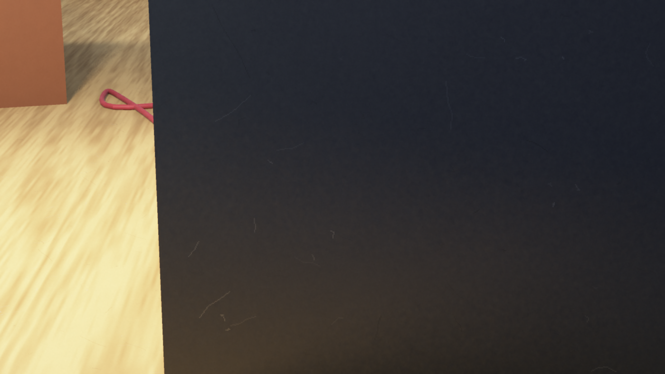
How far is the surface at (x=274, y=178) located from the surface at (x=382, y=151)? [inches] 1.5 inches
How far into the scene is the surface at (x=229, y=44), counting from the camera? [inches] 17.1 inches
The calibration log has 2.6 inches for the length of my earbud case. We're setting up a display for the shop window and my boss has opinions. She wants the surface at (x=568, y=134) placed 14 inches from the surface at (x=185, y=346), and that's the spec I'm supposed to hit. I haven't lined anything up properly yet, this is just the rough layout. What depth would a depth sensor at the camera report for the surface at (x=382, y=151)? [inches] 17.2 inches
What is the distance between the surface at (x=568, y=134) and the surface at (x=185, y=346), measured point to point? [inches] 6.1 inches
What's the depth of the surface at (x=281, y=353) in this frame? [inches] 18.1 inches
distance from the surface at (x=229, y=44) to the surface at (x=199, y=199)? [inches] 2.2 inches
